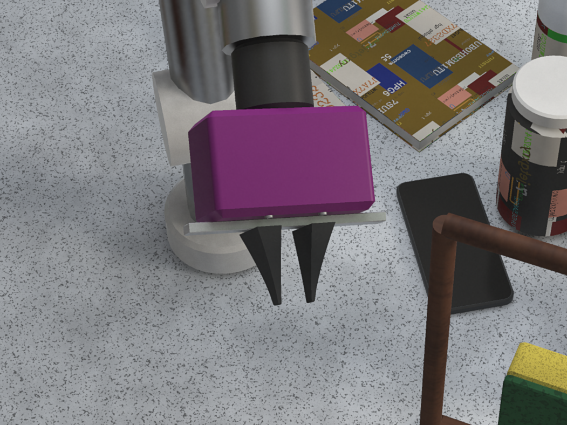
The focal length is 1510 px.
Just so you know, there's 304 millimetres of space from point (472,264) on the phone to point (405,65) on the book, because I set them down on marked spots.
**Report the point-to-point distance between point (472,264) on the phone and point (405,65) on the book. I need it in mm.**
304 millimetres

